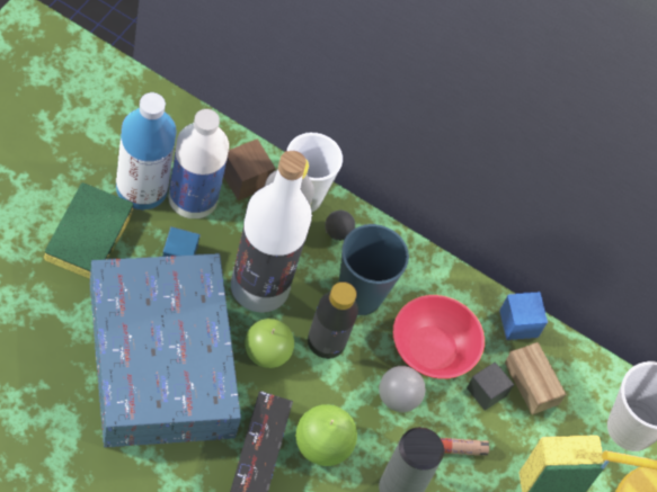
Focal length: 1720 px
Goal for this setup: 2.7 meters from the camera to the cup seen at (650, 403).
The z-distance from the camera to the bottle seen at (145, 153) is 2.11 meters.
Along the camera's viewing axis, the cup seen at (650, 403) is 2.08 meters out.
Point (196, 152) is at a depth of 2.11 meters.
